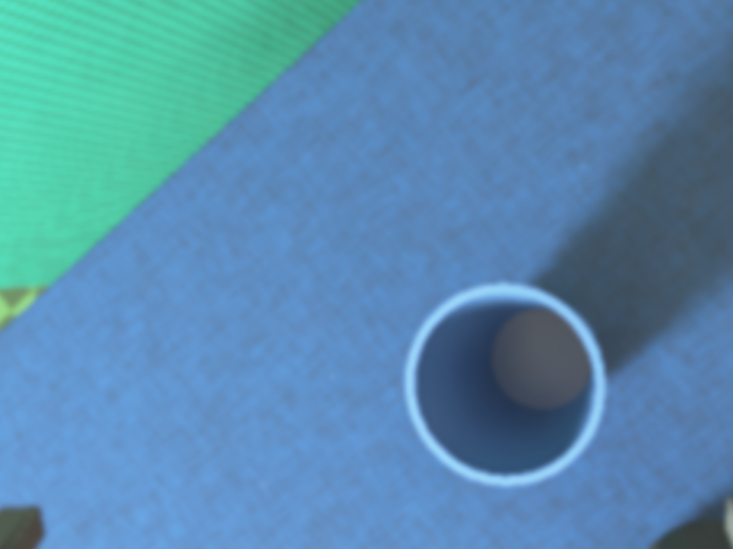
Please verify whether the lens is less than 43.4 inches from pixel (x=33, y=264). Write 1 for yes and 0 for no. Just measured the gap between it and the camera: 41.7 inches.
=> 1
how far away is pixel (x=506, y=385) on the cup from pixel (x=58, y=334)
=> About 8.4 inches
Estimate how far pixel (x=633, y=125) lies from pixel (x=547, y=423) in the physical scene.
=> About 5.1 inches
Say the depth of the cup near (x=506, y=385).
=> About 18.6 inches
